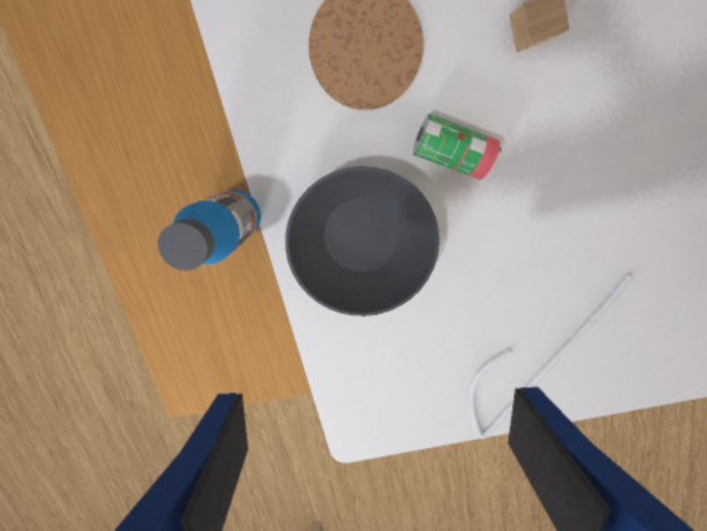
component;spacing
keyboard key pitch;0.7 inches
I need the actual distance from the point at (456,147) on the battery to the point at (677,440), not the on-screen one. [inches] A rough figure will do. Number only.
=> 66
